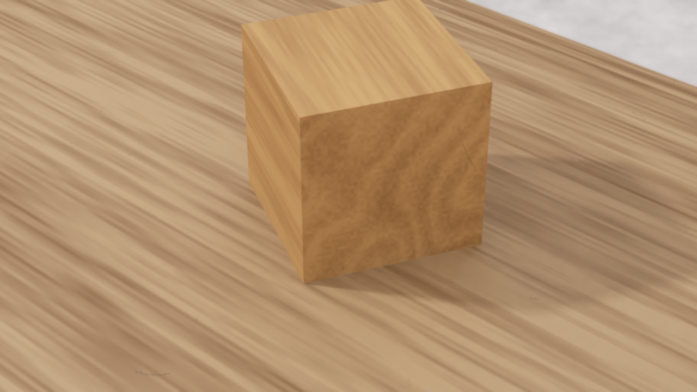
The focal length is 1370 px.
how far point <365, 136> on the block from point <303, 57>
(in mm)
35
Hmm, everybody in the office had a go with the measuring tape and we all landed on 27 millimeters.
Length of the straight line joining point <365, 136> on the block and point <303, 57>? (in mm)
27
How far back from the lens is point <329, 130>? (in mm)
300
